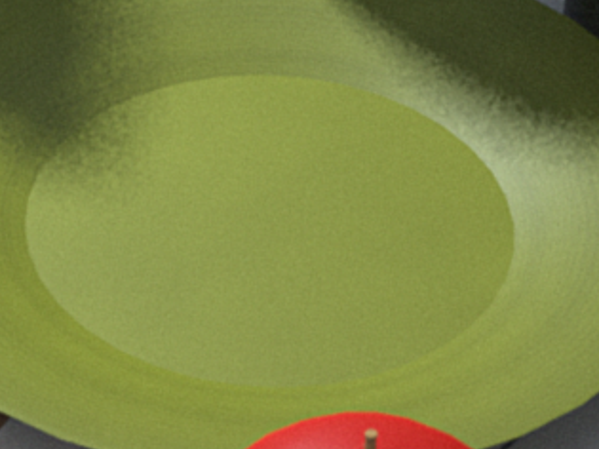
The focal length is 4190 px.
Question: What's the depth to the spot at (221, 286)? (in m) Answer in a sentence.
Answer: The camera is 1.032 m from the spot at (221, 286).

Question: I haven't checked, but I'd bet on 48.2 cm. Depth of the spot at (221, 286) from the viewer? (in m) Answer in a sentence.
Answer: That's 1.032 m.

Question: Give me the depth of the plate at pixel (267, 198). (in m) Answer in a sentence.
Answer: I'd estimate 1.059 m.

